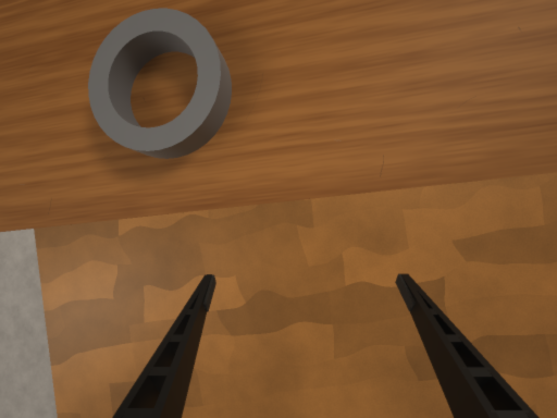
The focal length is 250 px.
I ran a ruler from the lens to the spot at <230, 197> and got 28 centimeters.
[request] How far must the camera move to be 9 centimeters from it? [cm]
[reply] 19 centimeters
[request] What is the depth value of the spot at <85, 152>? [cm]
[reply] 31.2 centimeters
